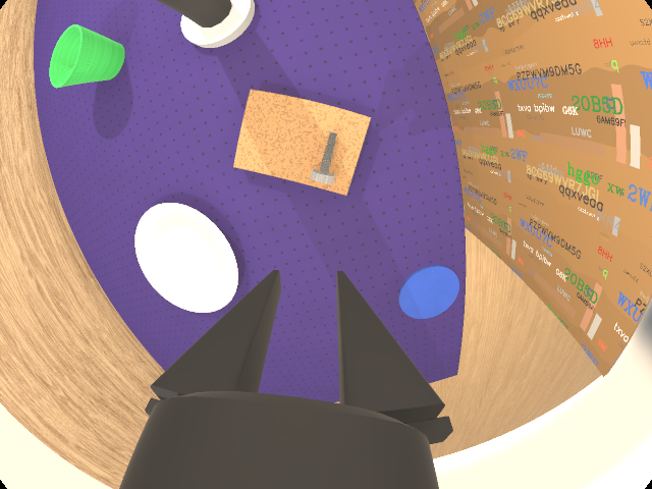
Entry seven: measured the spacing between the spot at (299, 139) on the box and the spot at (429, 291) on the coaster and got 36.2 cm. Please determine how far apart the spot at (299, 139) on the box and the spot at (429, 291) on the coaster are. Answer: 36.2 cm
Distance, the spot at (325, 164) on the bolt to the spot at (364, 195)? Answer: 9.7 cm
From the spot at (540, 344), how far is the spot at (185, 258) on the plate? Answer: 327.3 cm
